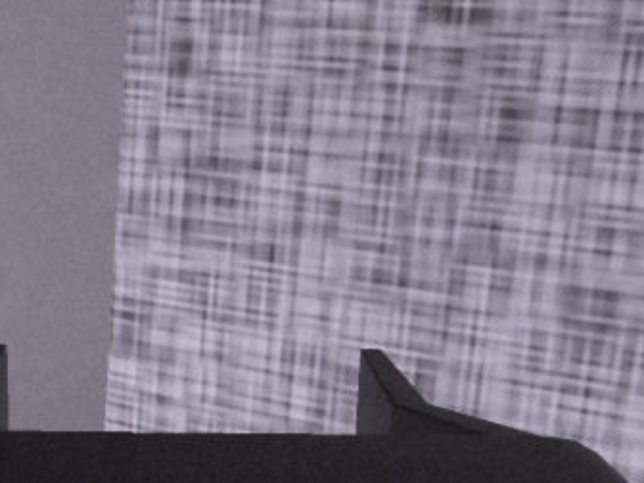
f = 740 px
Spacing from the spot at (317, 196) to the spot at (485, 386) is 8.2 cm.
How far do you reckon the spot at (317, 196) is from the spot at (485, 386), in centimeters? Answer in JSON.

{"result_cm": 8.2}

